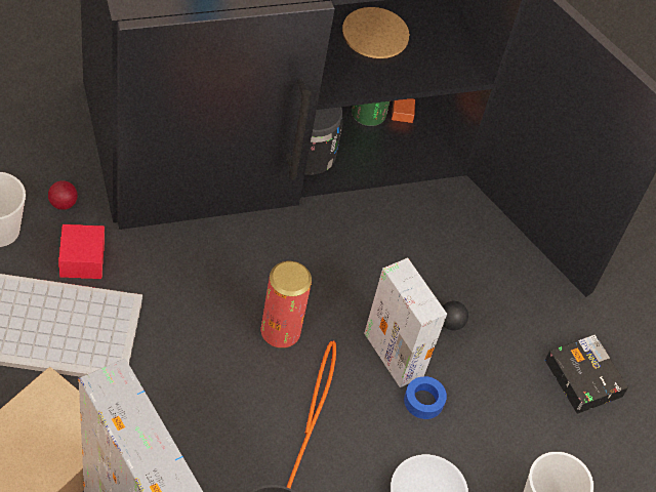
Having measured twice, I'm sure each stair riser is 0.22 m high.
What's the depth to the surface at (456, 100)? 1.96 m.
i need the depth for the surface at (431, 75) 1.82 m.
